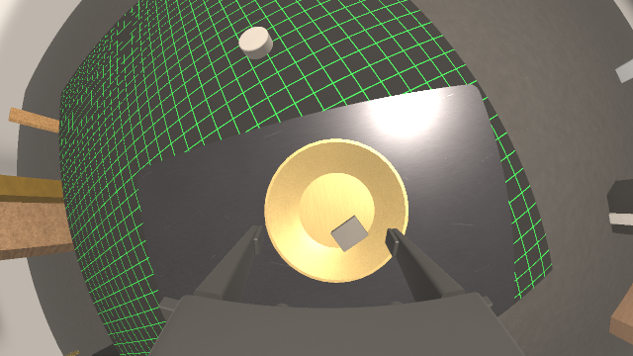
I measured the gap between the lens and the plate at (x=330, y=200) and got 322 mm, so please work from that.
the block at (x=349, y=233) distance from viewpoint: 293 mm
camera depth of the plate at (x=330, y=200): 322 mm
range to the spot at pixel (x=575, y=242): 928 mm
